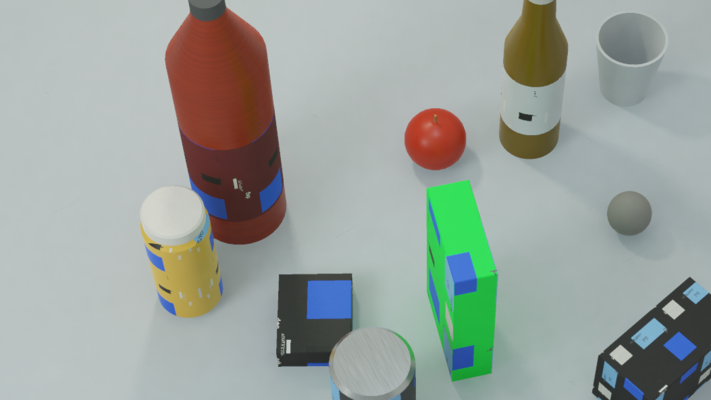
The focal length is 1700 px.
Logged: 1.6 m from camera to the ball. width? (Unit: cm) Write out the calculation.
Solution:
Depth = 160.0 cm (given)
Edges: (607, 213), (651, 213)
Size in pixels = 651 − 607 = 44 px
Physical size = depth × size in pixels ÷ focal length = 160.0 × 44 ÷ 1700 = 4.1 cm
